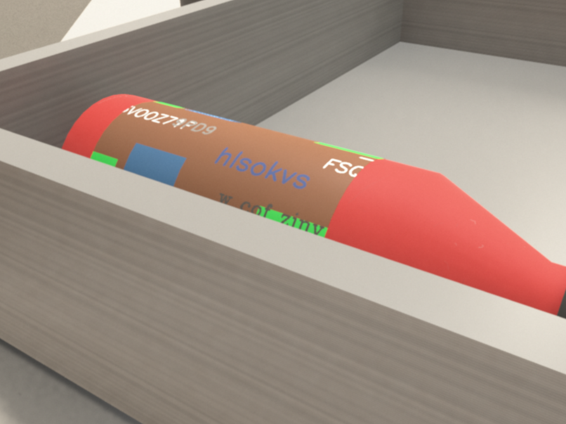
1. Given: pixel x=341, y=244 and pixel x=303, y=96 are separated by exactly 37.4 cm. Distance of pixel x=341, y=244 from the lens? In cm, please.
14.9cm
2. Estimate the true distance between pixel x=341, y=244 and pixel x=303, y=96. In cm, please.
37.4cm
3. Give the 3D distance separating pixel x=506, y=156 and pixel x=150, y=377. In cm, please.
29.8cm
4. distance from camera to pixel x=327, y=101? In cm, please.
50cm
